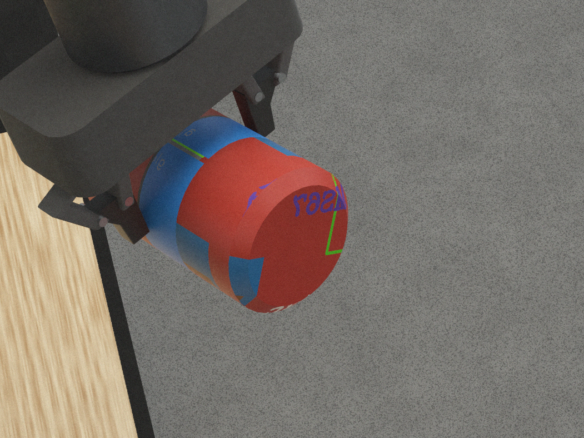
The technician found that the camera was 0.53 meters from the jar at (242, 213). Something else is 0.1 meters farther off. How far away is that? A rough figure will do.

Going by the figure you gave, it's 0.63 meters.

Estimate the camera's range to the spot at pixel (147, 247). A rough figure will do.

1.49 meters from the camera.

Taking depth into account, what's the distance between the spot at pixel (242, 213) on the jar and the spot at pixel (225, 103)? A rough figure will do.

I get 1.08 meters.

